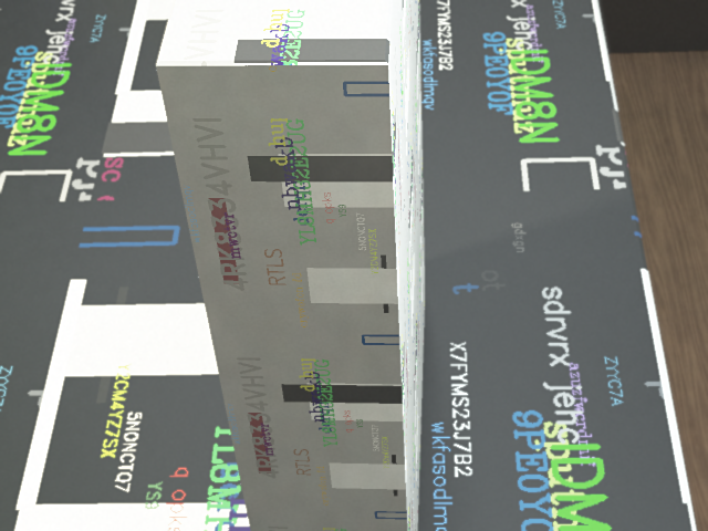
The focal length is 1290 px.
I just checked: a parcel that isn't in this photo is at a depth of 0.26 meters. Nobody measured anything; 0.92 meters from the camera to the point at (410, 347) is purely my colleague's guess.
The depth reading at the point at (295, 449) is 0.388 meters.
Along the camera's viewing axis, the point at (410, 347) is 0.434 meters out.
